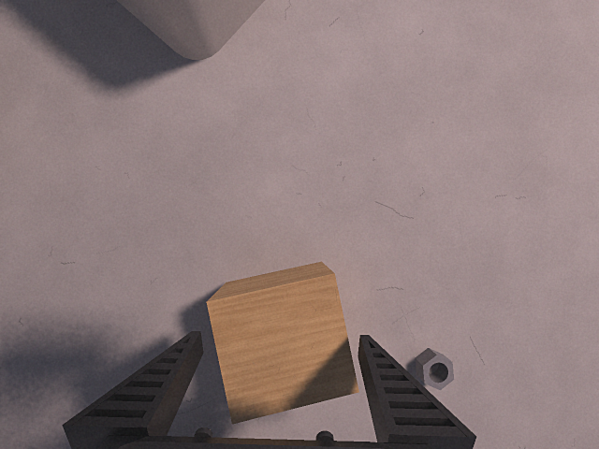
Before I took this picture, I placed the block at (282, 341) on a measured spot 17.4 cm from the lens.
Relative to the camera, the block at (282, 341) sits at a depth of 17.4 cm.
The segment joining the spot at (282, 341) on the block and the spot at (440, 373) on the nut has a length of 16.1 cm.
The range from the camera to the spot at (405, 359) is 24.1 cm.
